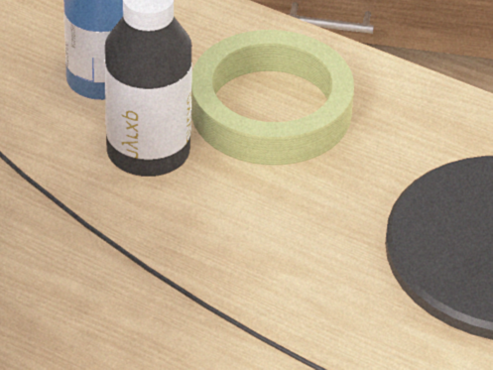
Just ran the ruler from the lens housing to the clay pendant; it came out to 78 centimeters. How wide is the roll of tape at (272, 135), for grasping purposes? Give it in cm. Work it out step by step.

Distance from the camera ≈ 140.2 cm
Edge pixels: (191, 97), (352, 97)
Apparent span = 352 − 191 = 161 px
Focal length ≈ 2240 px
Actual span = distance from the camera × apparent span / focal length = 140.2 × 161 / 2240 = 10.1 cm
